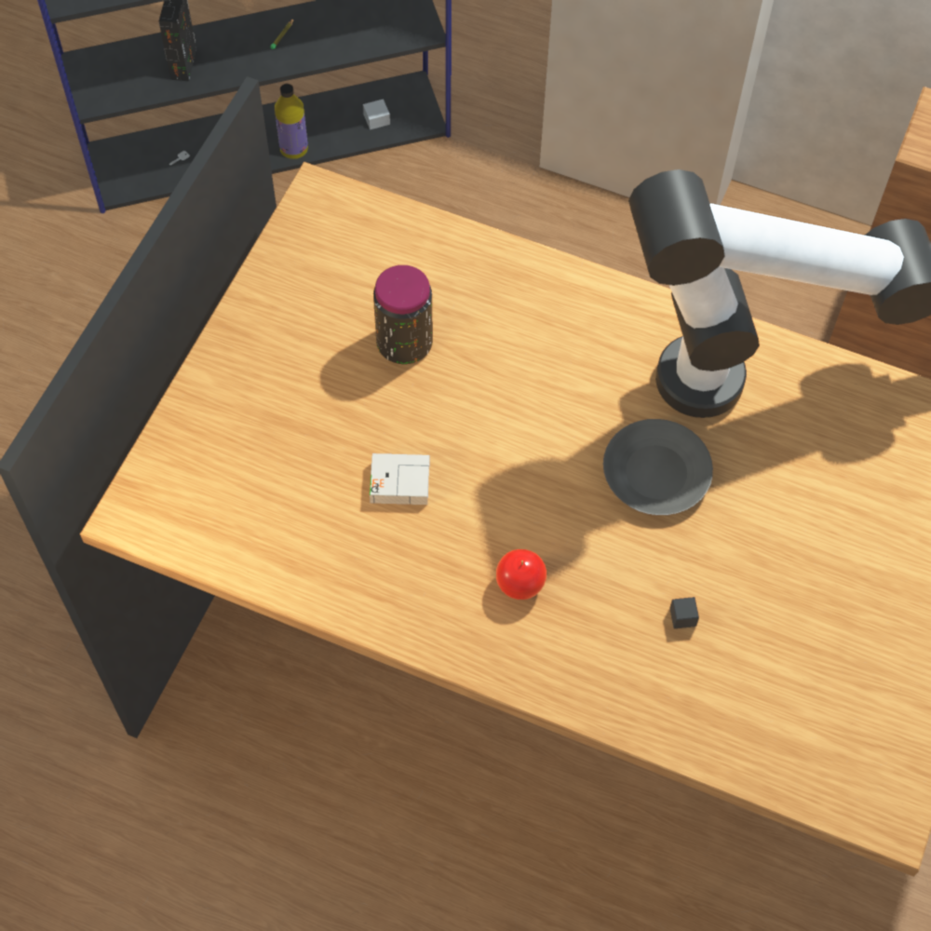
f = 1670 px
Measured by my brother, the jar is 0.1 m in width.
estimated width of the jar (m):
0.1
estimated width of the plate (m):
0.19
